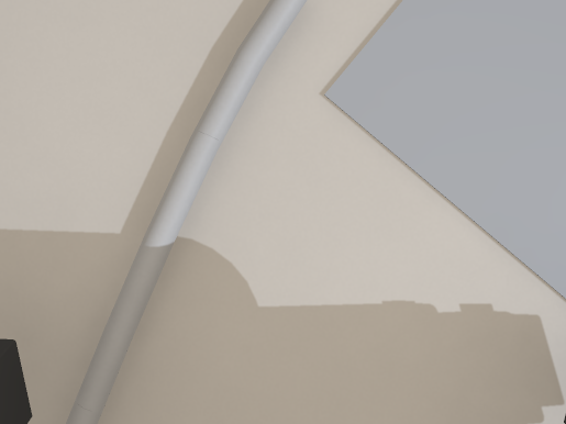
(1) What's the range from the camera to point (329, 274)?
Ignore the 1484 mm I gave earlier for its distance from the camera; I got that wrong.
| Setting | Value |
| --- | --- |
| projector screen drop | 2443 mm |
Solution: It's 111 mm away.
